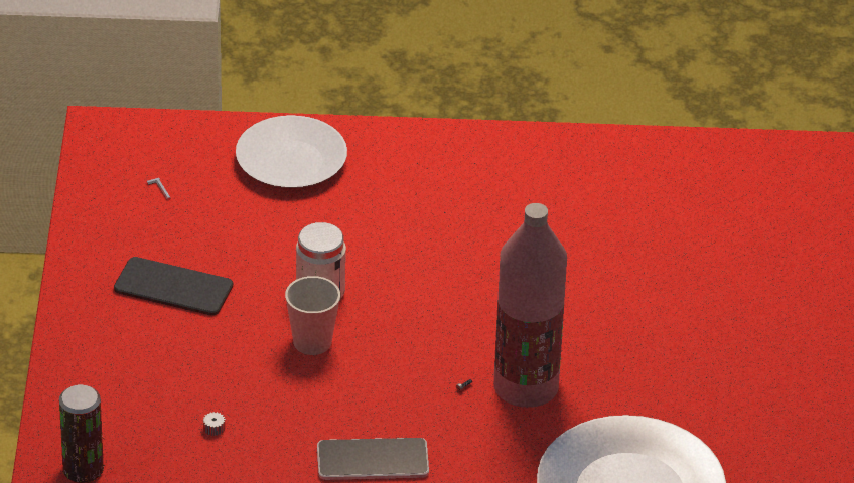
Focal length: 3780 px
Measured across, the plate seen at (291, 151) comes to 0.16 metres.
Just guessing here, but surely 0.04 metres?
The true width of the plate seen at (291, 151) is 0.16 metres.
